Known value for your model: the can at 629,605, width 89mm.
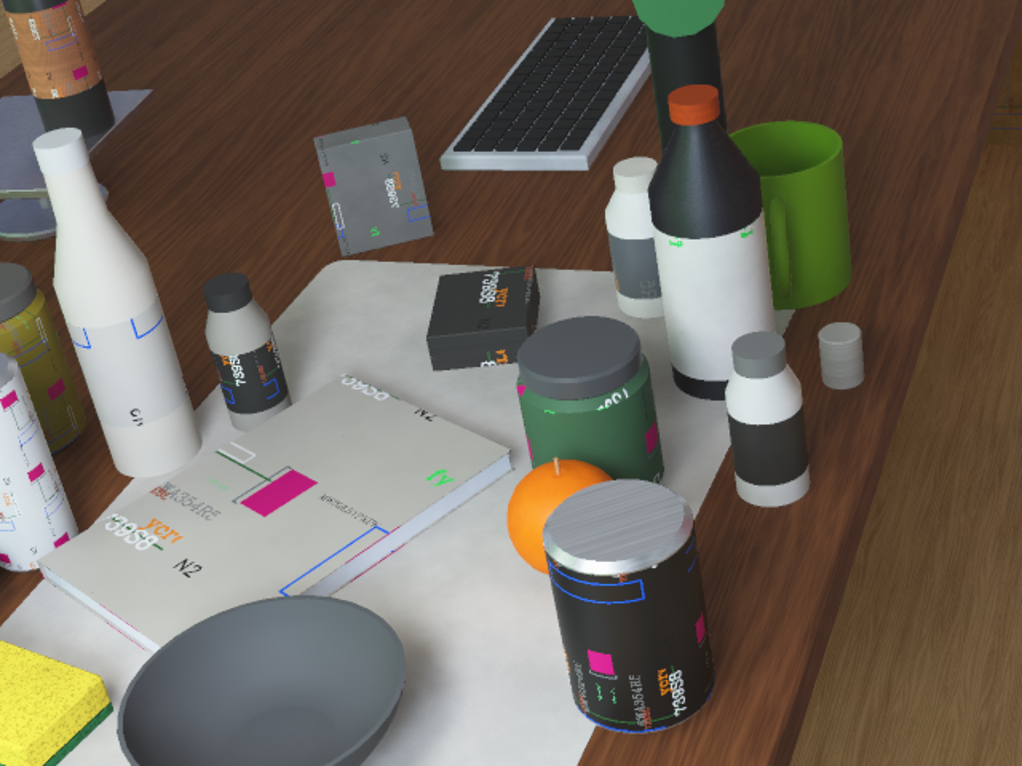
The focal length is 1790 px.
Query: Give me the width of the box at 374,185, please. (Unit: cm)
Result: Roughly 9 centimetres
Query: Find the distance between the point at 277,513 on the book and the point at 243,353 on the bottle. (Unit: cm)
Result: Roughly 16.2 centimetres
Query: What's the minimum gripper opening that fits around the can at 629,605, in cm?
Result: 8.9 centimetres
